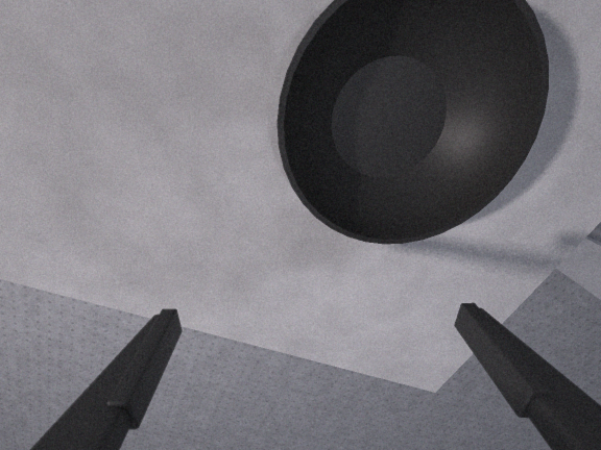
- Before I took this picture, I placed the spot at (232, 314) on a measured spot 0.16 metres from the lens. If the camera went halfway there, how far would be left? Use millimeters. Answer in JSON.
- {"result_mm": 80}
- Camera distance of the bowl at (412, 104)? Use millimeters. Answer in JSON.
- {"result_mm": 110}
